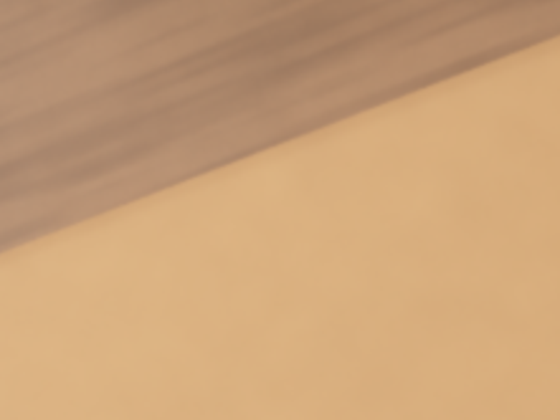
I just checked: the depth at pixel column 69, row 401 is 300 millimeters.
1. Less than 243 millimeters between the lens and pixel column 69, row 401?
No
